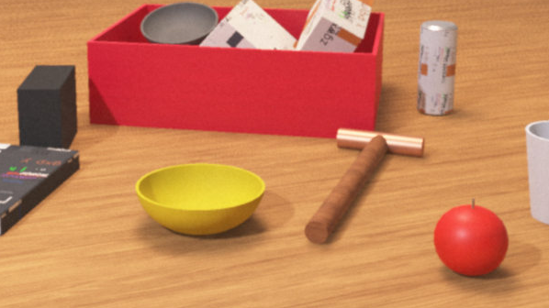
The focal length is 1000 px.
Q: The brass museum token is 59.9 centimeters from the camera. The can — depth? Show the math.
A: Real span ≈ 13.8 cm
Endpoints: (434, 116), (439, 21)
Span in pixels = √((439 - 434)² + (116 - 21)²) = 95 px
Depth = focal length · real span / span in pixels = 1000 · 13.8 / 95 = 145.3 cm
